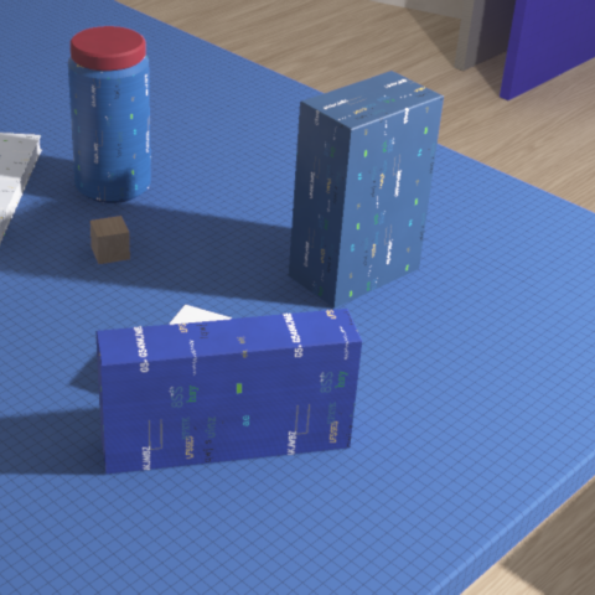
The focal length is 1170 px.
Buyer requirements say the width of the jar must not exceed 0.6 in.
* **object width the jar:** 2.7 in
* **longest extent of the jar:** 6.1 in
